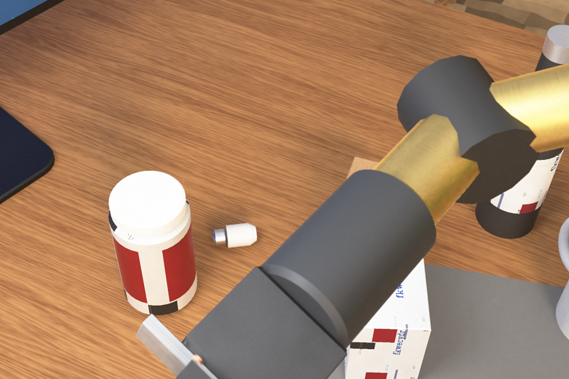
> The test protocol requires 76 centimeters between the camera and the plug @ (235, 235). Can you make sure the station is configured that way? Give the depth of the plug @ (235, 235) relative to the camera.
The range from the camera to the plug @ (235, 235) is 81.7 centimeters.
